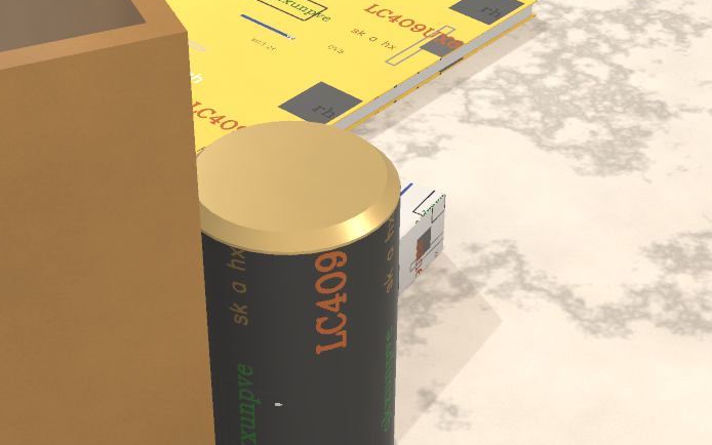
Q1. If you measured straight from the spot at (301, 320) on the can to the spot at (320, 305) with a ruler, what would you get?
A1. Around 0.008 metres

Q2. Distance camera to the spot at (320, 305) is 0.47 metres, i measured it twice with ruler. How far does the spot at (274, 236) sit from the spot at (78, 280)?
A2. Around 0.092 metres

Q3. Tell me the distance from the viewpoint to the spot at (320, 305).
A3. 0.47 metres

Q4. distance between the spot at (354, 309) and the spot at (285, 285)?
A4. Around 0.025 metres

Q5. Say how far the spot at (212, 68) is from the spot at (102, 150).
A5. Around 0.396 metres

